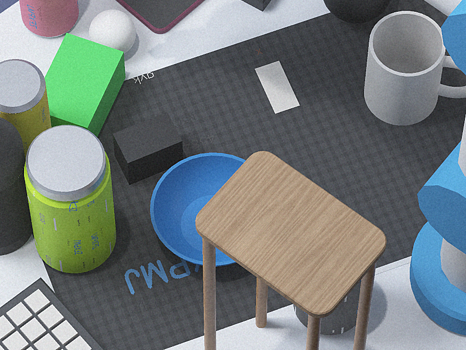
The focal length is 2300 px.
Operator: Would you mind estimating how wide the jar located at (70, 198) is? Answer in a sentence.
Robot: It's about 0.07 metres across.
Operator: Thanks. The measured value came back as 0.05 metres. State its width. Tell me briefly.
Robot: 0.05 metres
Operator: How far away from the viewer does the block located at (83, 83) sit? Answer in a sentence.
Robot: It's 1.46 metres away.
